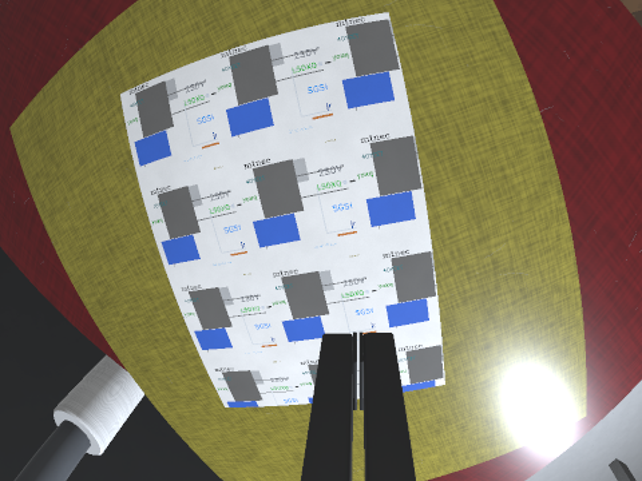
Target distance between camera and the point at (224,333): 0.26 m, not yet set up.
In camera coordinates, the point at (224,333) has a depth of 0.28 m.
